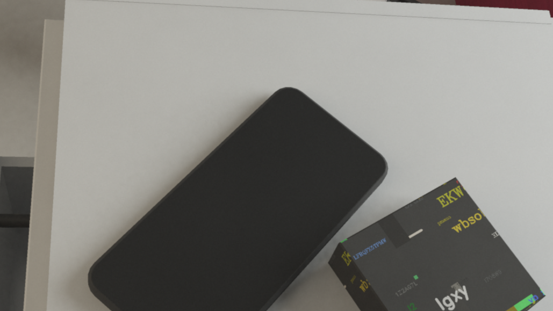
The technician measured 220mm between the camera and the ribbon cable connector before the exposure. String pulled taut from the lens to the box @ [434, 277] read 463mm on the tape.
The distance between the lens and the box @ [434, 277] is 463mm.
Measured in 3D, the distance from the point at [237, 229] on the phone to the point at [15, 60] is 1003mm.
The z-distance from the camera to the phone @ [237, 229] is 482mm.
